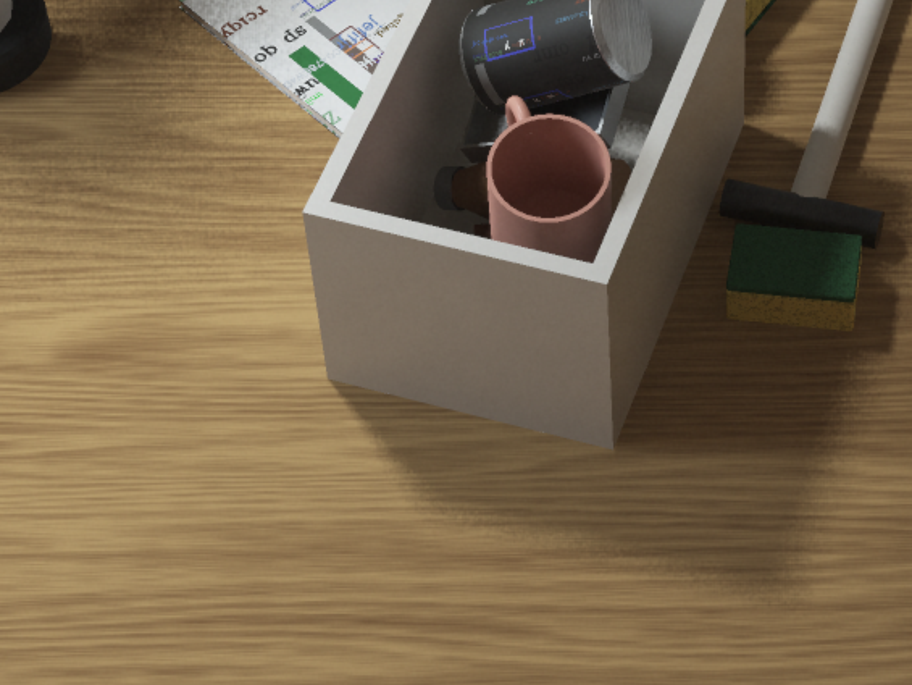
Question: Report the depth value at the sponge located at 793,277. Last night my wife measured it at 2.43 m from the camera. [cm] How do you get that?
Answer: Depth ≈ 243.0 cm (from the question)
There's nothing to calculate: the depth is 243.0 cm.
